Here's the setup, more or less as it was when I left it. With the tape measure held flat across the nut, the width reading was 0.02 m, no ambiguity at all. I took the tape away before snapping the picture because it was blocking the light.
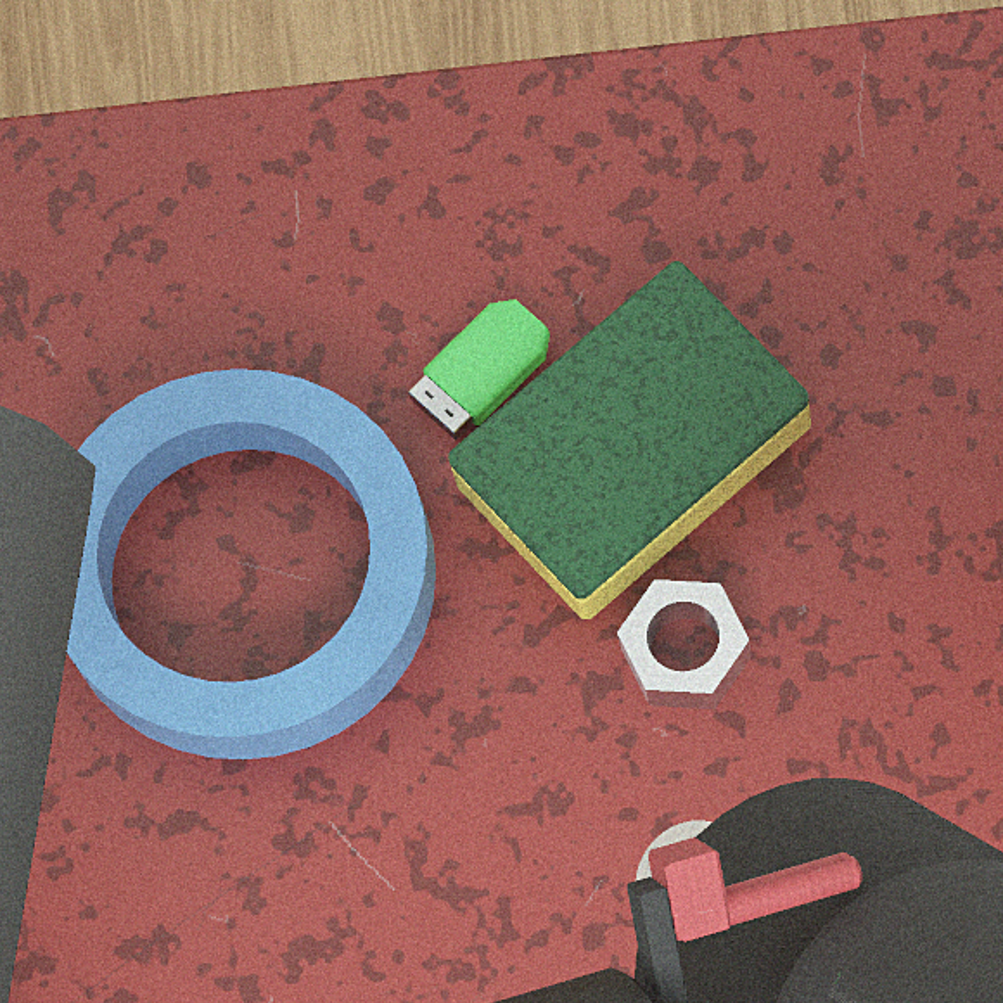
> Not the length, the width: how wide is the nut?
0.02 m
